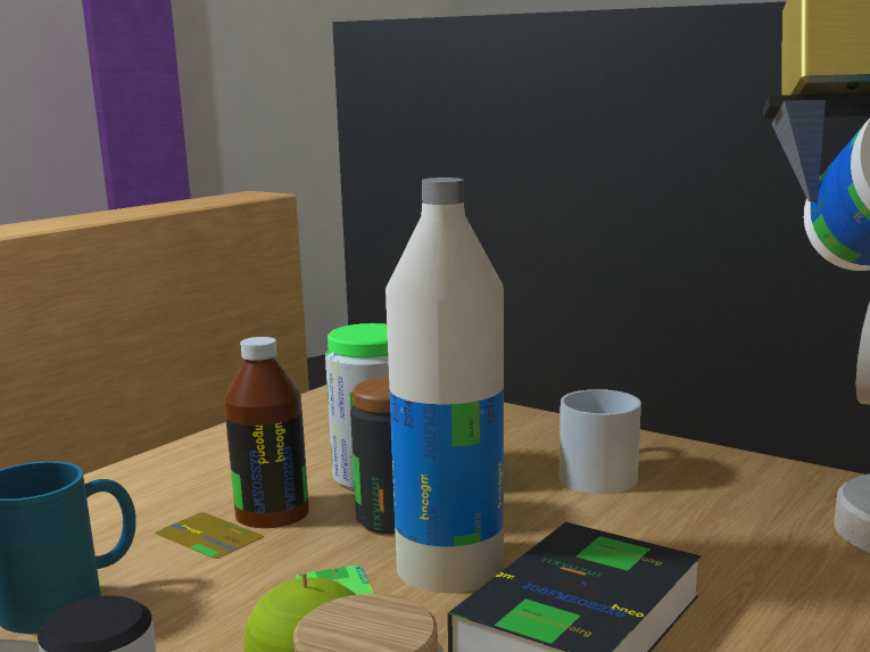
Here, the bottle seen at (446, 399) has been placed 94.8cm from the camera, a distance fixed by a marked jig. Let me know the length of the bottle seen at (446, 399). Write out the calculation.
Distance from the camera = 94.8 cm, as given
Endpoints: (444, 178), (444, 592)
Size in the image = 592 − 178 = 414 px
Focal length ≈ 1010 px
Actual size = distance from the camera × size in the image ÷ focal length = 94.8 × 414 ÷ 1010 = 38.9 cm
